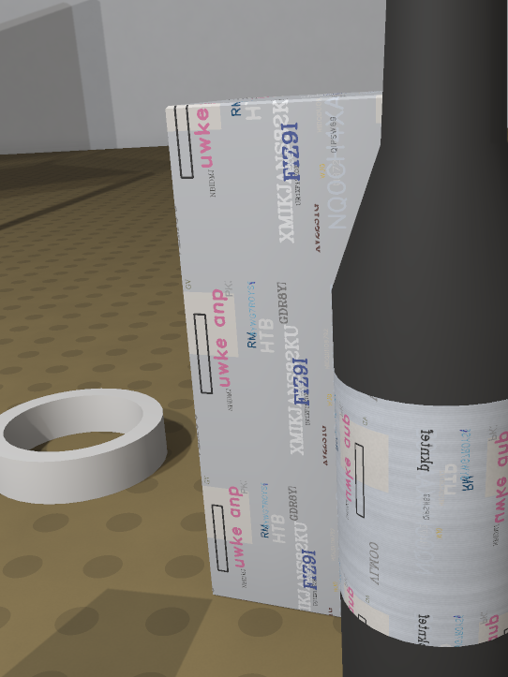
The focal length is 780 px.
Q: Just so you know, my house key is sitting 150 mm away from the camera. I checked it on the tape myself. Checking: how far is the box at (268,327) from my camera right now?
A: Approximately 264 mm
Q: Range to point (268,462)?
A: Approximately 282 mm
